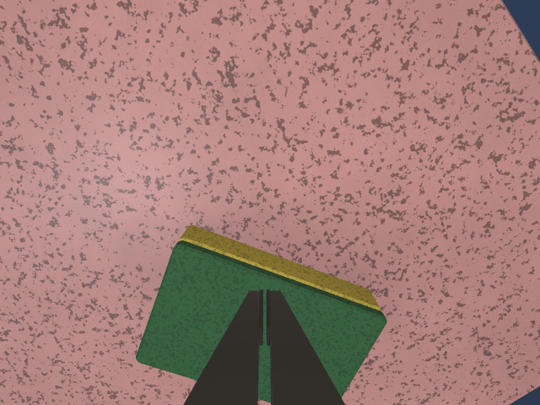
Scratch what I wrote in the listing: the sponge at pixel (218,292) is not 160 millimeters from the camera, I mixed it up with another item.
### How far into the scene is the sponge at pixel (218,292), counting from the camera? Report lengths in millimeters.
135 millimeters

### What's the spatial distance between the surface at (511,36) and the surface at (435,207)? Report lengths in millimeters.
79 millimeters

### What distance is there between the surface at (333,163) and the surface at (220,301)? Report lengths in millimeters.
82 millimeters

